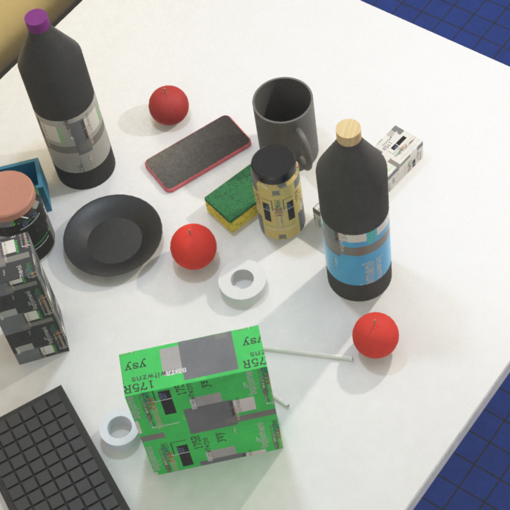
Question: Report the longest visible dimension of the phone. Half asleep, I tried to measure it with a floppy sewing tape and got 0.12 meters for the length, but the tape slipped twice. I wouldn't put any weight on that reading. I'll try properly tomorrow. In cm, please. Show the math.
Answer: Depth ≈ 198.2 cm
Edge pixels: (154, 178), (240, 128)
Size in pixels = √((240 − 154)² + (178 − 128)²) = 99 px
Focal length ≈ 1350 px
Physical size = depth × size in pixels ÷ focal length = 198.2 × 99 ÷ 1350 = 14.5 cm
